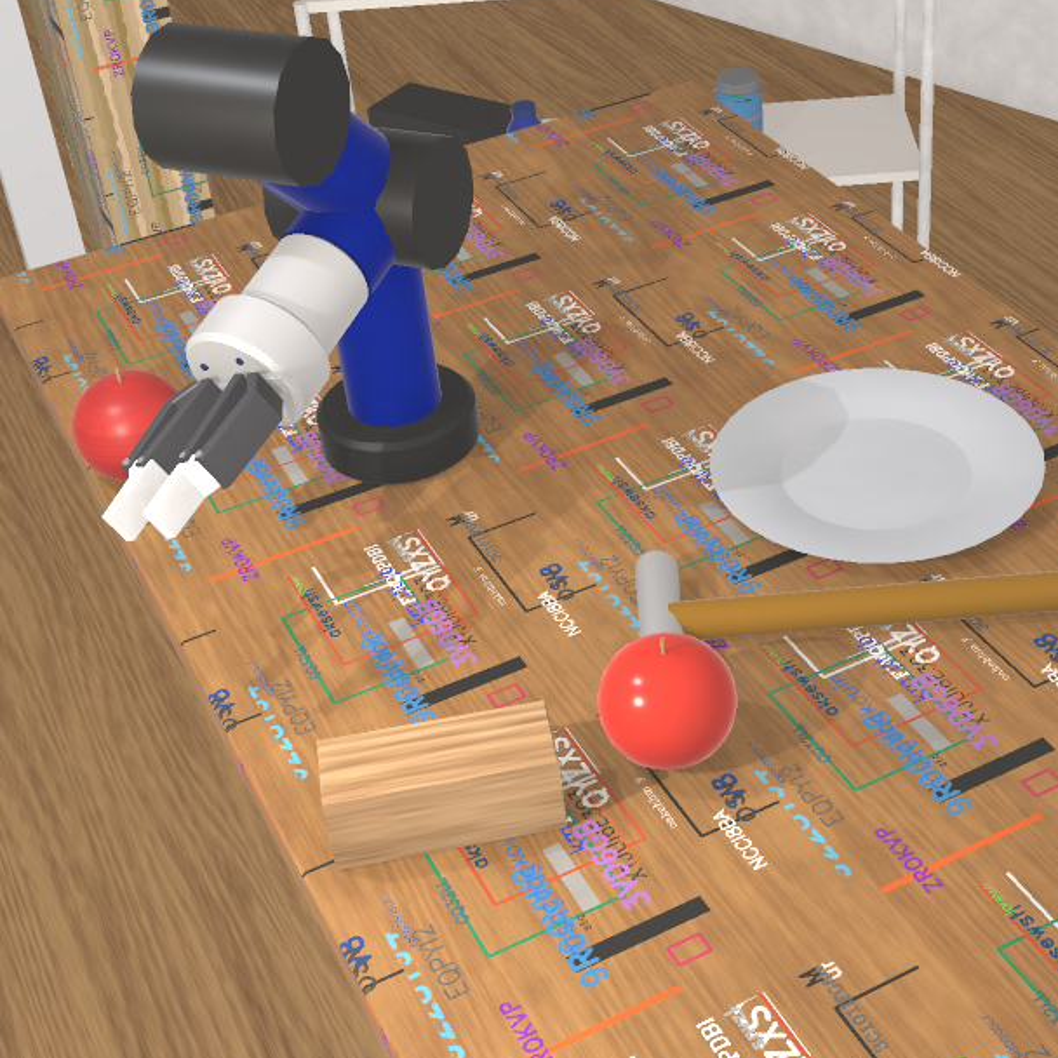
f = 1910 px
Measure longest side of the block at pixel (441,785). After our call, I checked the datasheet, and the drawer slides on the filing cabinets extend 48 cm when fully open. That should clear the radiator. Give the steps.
Distance from the camera ≈ 101.4 cm
Edges: (322, 806), (557, 764)
Size in the image = √((557 − 322)² + (806 − 764)²) = 239 px
Actual size = distance from the camera × size in the image / focal length = 101.4 × 239 / 1910 = 12.7 cm
